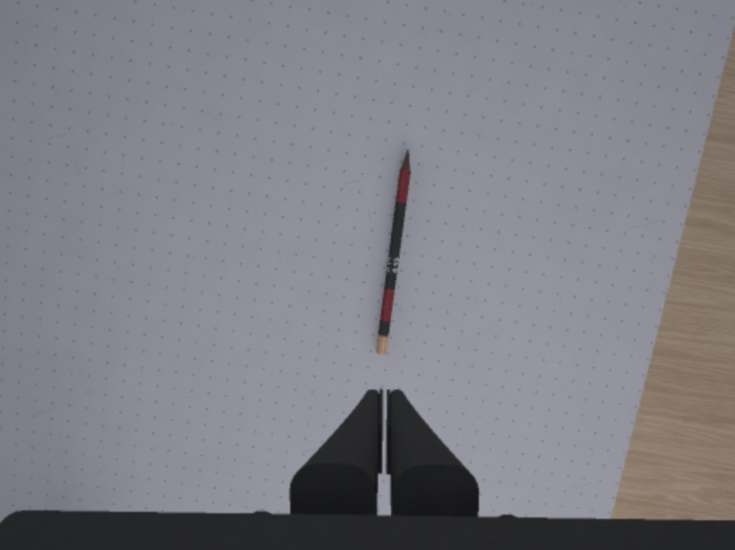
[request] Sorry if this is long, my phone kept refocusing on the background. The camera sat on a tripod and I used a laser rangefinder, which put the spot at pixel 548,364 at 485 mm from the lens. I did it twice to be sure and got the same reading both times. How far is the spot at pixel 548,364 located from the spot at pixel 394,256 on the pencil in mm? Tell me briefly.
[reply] It comes to 167 mm.
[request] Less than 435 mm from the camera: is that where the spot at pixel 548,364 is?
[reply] no
